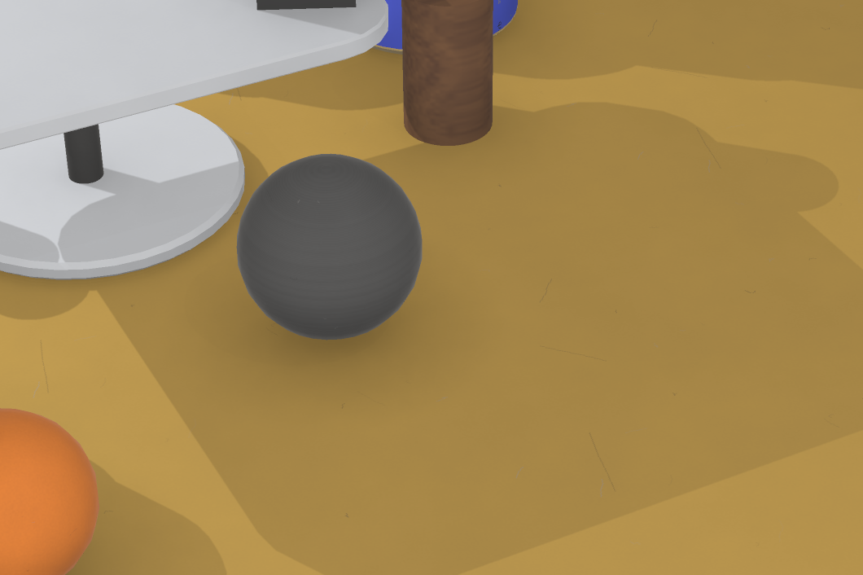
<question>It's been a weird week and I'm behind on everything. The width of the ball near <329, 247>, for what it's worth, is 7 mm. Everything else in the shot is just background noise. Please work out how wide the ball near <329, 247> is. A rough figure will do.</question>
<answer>I think there's been a mix-up: it looks like 7 cm, not 7 mm.</answer>
